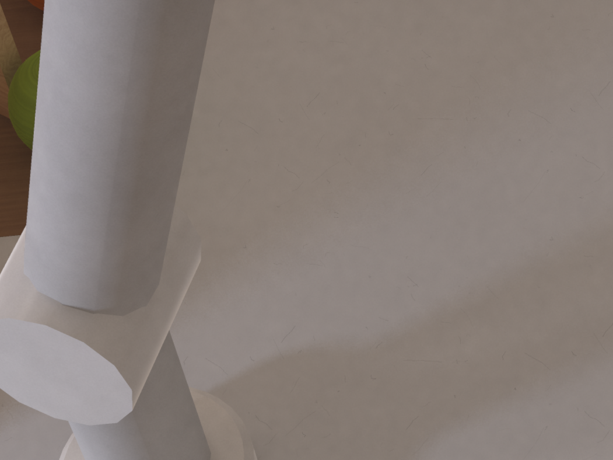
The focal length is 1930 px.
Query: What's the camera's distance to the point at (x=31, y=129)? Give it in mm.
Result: 1008 millimetres
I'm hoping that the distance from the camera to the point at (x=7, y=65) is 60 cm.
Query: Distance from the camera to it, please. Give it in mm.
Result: 1030 millimetres
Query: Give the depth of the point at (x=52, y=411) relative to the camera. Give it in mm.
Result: 778 millimetres
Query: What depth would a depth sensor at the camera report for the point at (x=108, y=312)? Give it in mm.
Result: 735 millimetres
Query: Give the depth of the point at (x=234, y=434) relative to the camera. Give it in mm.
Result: 875 millimetres
